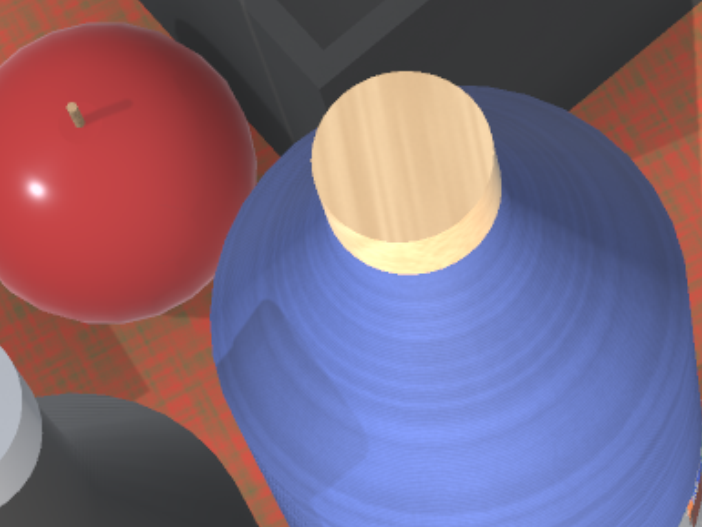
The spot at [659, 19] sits 940 millimetres from the camera.
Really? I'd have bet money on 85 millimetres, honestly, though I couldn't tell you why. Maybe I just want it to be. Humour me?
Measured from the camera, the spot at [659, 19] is 940 millimetres away.
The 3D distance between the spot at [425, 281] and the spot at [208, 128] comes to 276 millimetres.
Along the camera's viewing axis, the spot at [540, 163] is 653 millimetres out.
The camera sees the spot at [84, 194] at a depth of 884 millimetres.
